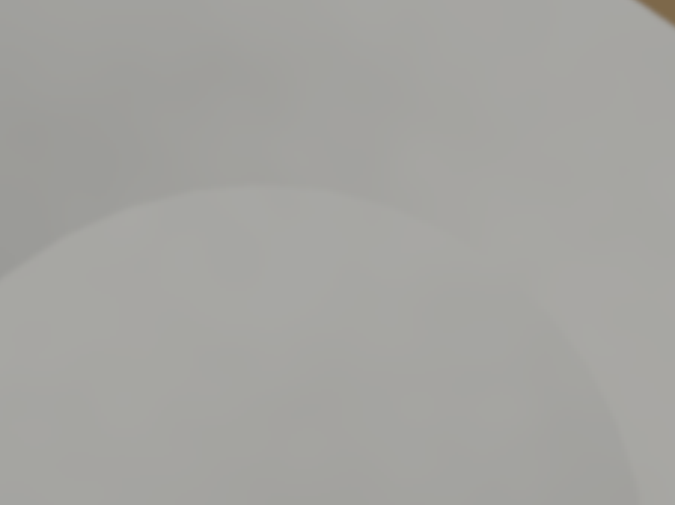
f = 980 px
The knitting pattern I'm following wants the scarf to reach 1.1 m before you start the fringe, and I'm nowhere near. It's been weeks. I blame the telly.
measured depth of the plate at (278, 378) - 0.17 m
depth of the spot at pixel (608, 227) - 0.17 m
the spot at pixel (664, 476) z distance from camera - 0.16 m
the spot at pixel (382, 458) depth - 0.17 m
